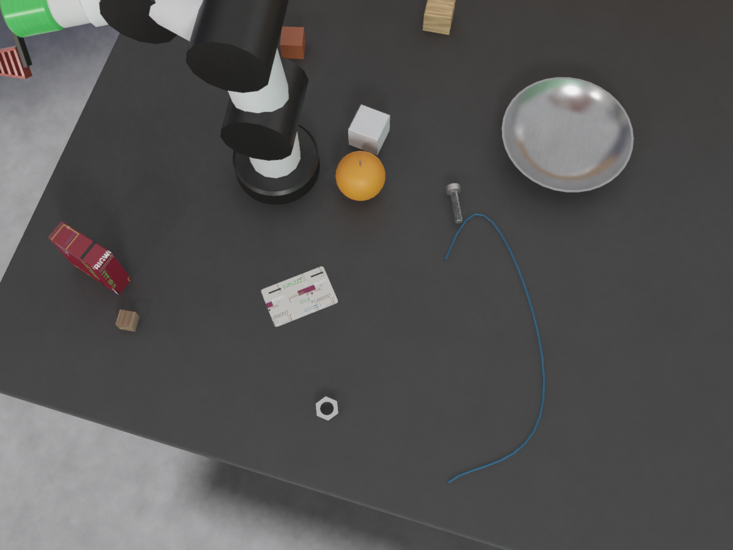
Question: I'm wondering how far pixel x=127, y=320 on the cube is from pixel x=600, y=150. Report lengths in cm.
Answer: 65.8 centimeters.

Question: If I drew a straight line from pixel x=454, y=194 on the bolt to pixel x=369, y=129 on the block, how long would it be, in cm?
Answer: 14.1 centimeters.

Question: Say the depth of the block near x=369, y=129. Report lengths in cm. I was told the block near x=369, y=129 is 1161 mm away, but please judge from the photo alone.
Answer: 112.7 centimeters.

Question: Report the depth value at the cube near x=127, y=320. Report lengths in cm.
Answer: 106 centimeters.

